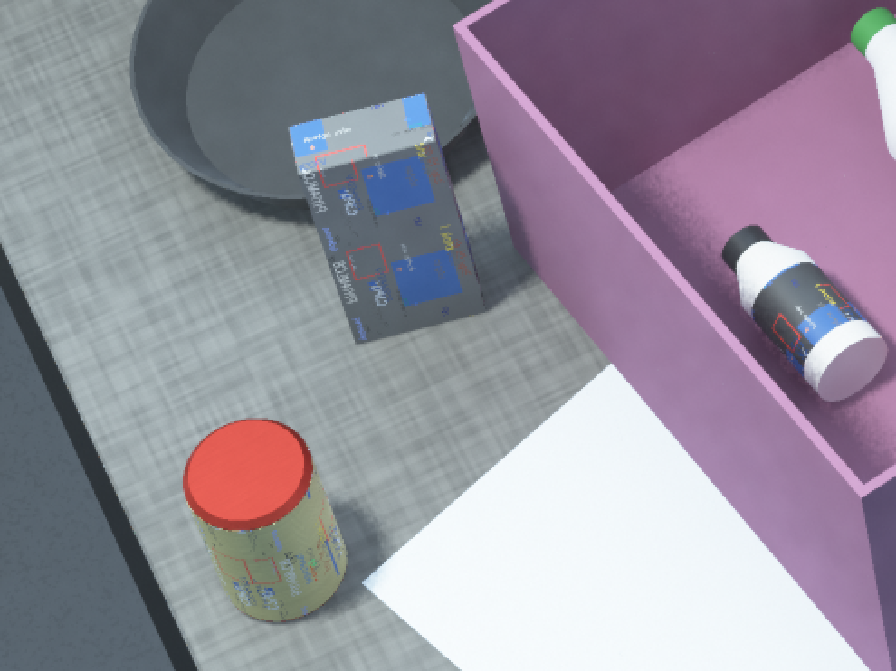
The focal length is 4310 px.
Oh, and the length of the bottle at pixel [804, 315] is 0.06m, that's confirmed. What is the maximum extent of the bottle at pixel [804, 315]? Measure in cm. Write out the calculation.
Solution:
Actual span ≈ 6.0 cm, as given
There's nothing to calculate: the length is 6.0 cm.
